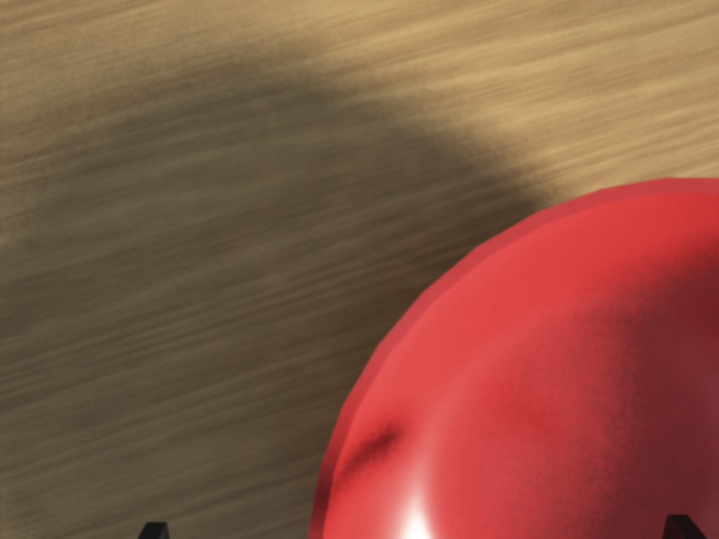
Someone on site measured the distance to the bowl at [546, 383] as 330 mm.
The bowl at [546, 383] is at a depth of 330 mm.
